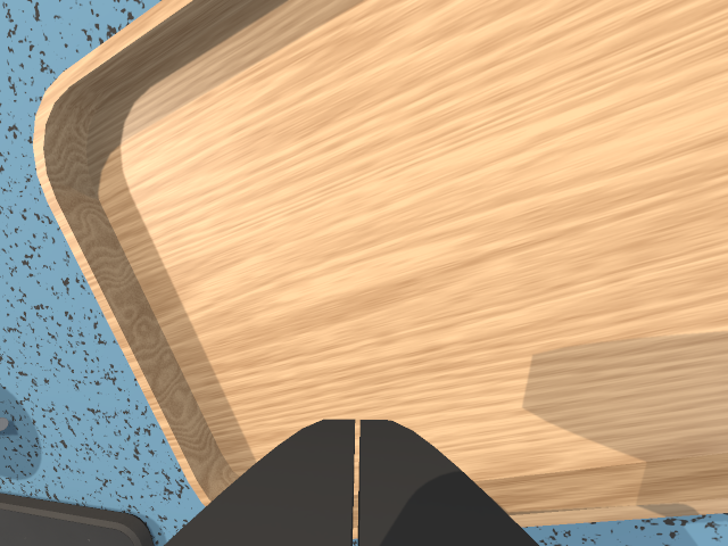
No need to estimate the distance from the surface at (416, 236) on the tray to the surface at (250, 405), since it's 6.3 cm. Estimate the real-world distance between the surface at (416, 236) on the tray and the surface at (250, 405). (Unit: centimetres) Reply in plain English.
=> It comes to 6.3 cm.
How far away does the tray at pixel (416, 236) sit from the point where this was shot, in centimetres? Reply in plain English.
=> The depth is 8.5 cm.
